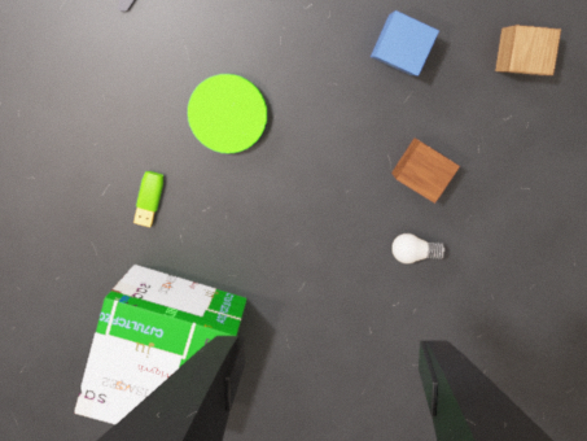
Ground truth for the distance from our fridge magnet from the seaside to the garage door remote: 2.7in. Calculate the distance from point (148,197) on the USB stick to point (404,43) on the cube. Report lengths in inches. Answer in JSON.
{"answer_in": 8.1}
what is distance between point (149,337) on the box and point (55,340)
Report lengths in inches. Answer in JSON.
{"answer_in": 4.5}
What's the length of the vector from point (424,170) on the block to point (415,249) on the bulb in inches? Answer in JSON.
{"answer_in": 2.3}
